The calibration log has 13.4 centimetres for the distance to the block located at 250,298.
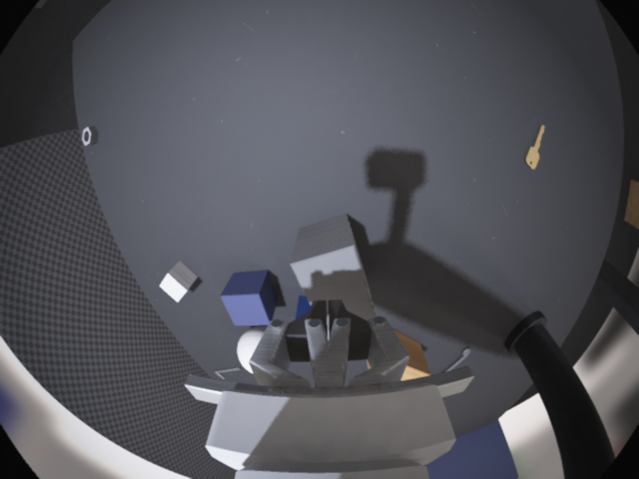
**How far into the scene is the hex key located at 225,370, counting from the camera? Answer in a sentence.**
The depth is 21.9 centimetres.

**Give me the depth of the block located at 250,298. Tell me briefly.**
13.4 centimetres.

